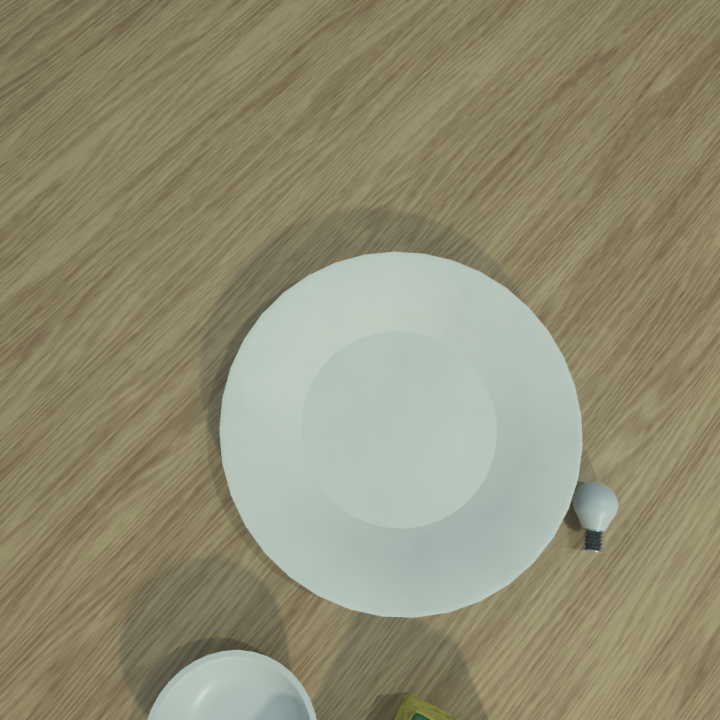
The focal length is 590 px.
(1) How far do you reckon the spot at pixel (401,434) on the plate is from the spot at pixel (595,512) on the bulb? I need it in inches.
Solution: ~5 inches
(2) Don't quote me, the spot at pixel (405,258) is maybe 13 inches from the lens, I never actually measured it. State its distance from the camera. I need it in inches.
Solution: 14 inches, roughly.
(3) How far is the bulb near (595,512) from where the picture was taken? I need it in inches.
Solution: Looks like 13 inches.
